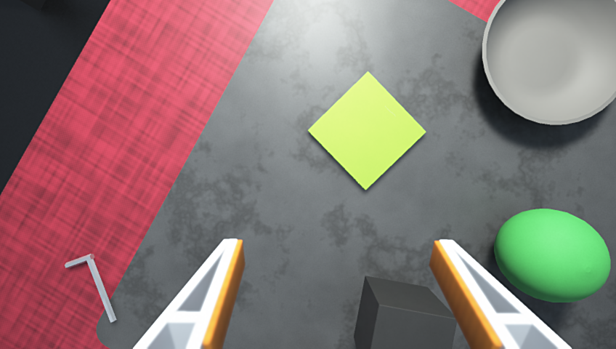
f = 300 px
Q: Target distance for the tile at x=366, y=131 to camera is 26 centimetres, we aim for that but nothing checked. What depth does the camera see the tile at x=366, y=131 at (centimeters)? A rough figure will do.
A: 25 centimetres
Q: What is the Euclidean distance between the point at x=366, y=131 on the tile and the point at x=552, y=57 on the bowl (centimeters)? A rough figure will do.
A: 16 centimetres
